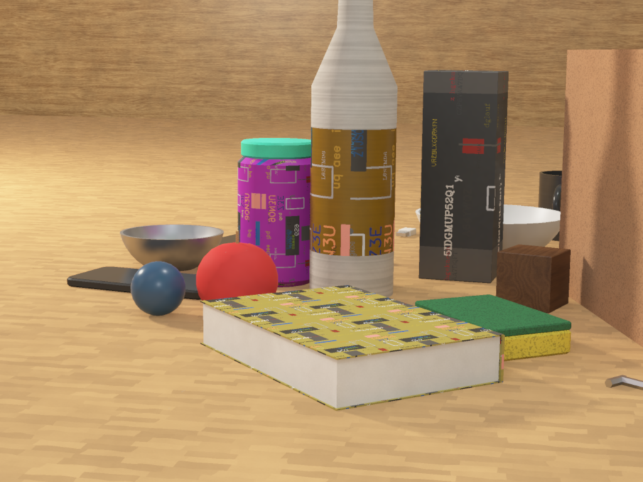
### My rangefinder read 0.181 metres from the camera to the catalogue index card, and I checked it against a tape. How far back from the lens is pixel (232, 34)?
The depth of pixel (232, 34) is 3.792 metres.

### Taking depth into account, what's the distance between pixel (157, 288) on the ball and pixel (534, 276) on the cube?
Taking depth into account, pixel (157, 288) on the ball and pixel (534, 276) on the cube are 0.315 metres apart.

